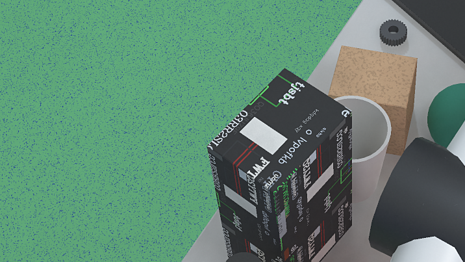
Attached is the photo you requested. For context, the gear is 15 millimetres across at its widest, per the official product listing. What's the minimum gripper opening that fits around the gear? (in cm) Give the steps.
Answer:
True span ~ 1.5 cm (given)
Answer: 1.5 cm
